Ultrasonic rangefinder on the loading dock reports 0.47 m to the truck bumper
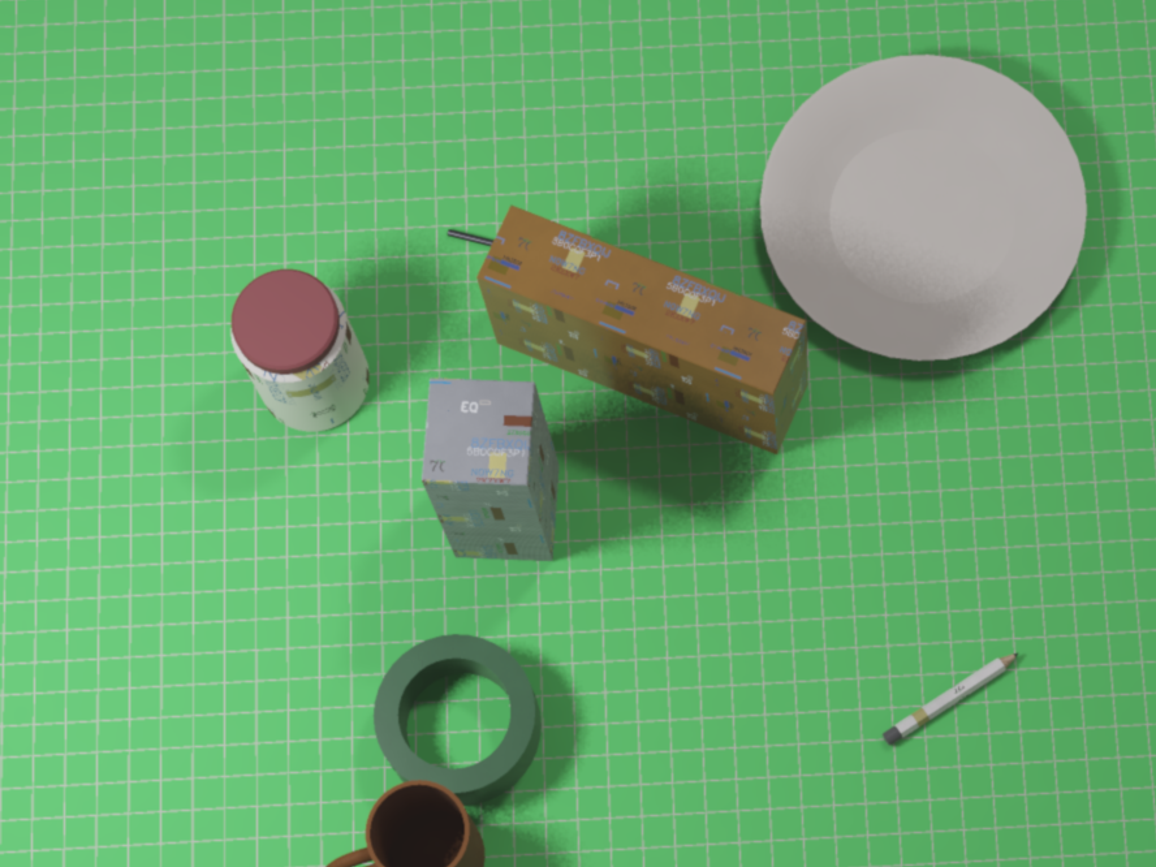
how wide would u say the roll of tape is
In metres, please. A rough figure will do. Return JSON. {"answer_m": 0.1}
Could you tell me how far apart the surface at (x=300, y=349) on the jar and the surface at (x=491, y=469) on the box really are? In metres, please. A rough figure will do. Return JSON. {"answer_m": 0.2}
